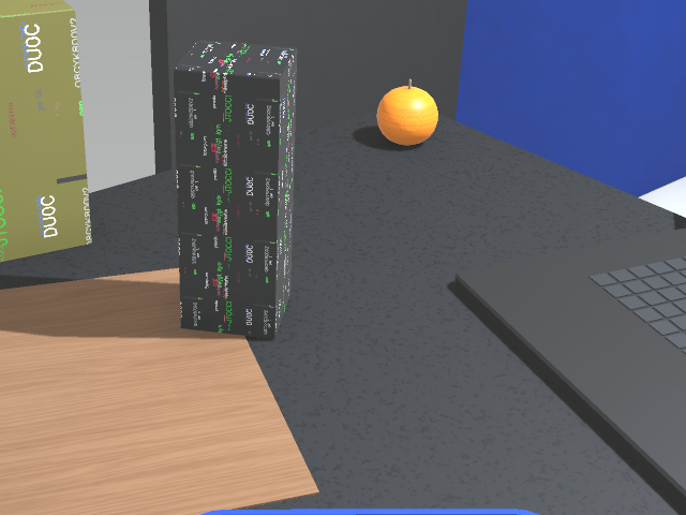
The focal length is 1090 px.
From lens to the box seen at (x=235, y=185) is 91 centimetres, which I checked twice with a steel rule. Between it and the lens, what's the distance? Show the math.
Depth: about 91.0 cm, as given
There's nothing to calculate: the depth is 91.0 cm.
